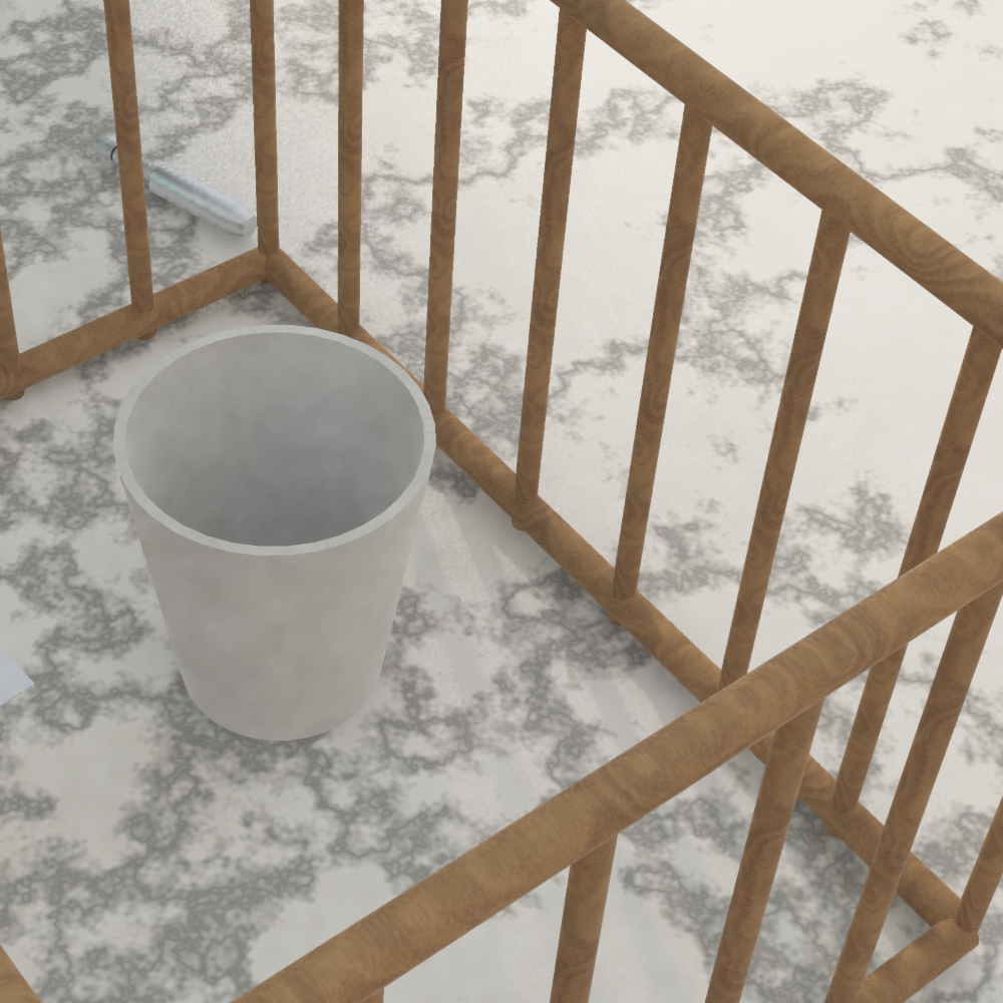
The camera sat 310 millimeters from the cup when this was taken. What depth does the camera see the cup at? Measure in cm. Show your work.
Distance from the camera = 31.0 cm (from the question)
So the depth is 31.0 cm.
